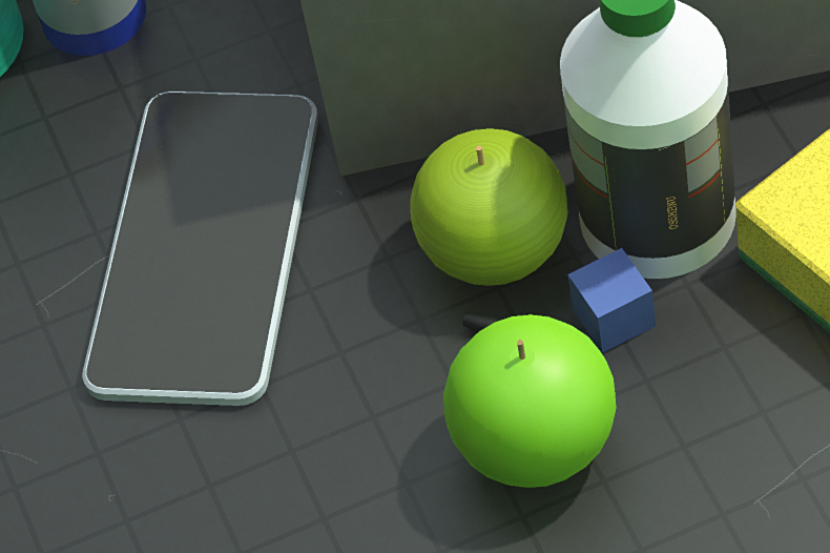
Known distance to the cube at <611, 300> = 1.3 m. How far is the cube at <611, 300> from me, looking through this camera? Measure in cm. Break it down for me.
Depth ~ 130.0 cm (as stated)
There's nothing to calculate: the depth is 130.0 cm.
